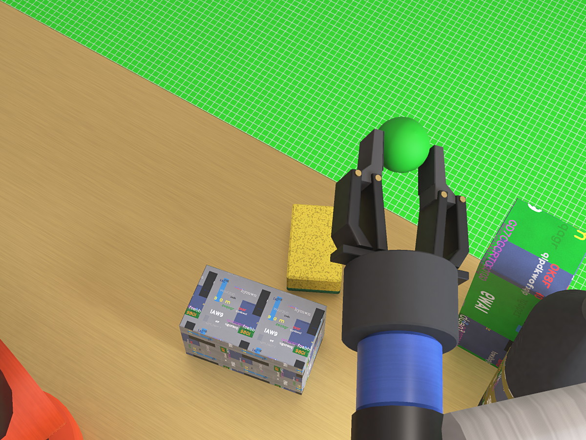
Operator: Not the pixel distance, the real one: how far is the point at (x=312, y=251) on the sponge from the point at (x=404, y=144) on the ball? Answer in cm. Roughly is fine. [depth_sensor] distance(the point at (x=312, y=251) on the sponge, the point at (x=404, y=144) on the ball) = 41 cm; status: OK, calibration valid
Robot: 41 cm
